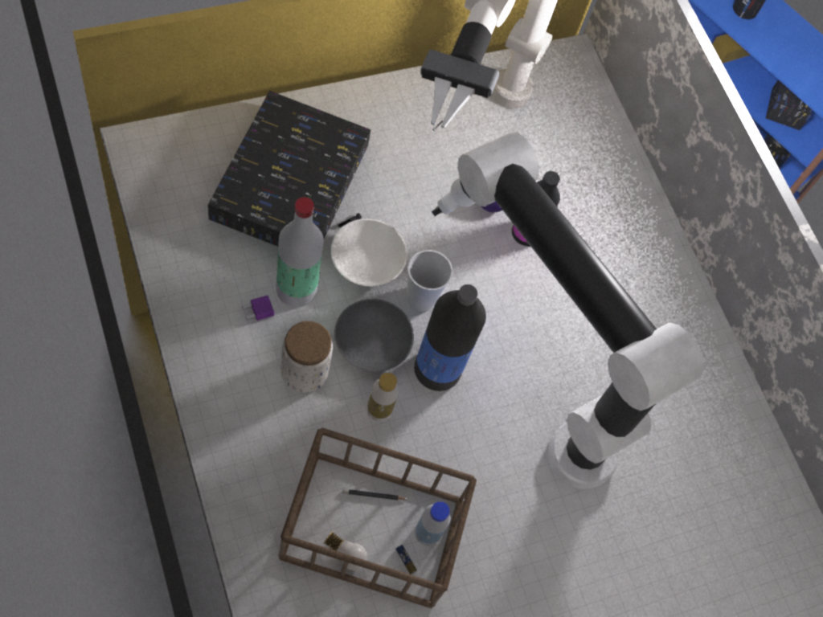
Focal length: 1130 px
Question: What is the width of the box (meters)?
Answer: Somewhere near 0.22 meters.

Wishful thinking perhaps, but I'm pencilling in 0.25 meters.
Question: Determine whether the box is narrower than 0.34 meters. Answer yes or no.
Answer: yes

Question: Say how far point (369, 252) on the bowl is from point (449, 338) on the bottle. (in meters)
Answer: Looks like 0.37 meters.

